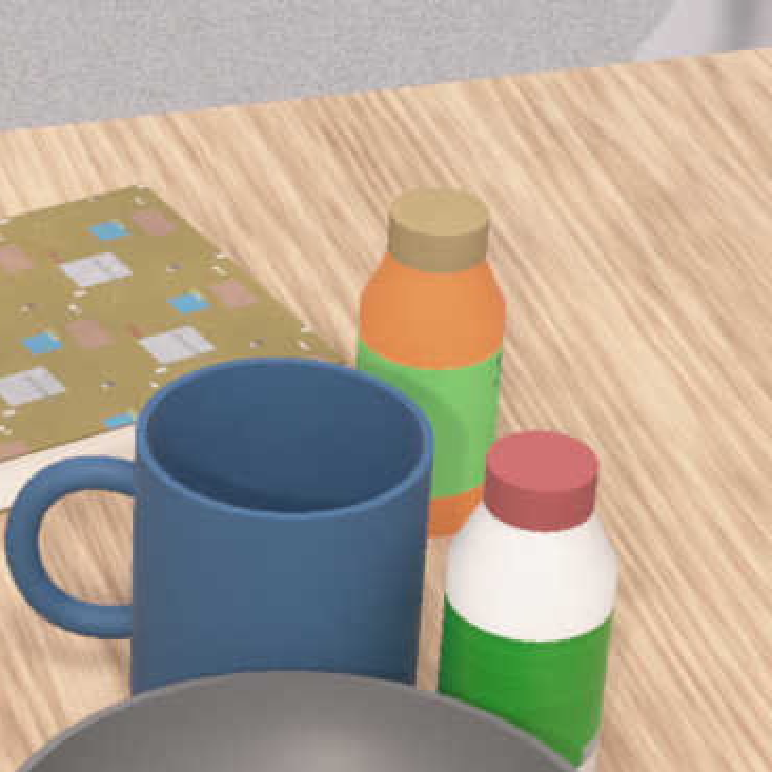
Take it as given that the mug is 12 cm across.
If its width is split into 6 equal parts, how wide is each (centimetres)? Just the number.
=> 2
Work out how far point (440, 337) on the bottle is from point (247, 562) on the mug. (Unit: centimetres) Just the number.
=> 13.3
